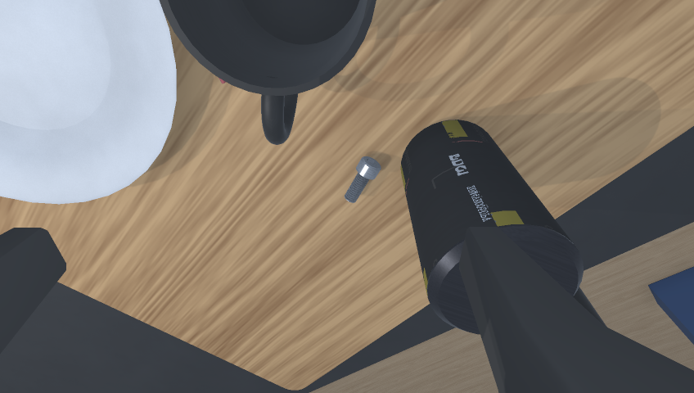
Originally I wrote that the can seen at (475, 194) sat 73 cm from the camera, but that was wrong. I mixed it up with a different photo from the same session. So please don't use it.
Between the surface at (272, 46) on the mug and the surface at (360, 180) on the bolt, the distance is 10.4 cm.
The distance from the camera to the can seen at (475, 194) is 16.5 cm.
